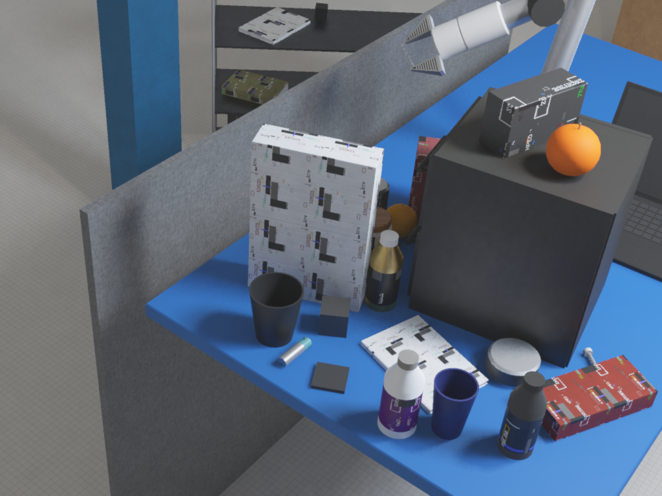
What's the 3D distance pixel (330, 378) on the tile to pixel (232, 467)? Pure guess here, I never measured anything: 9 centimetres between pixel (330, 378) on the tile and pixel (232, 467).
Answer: About 104 centimetres.
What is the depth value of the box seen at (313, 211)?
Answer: About 156 centimetres.
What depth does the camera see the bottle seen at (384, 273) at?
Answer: About 161 centimetres.
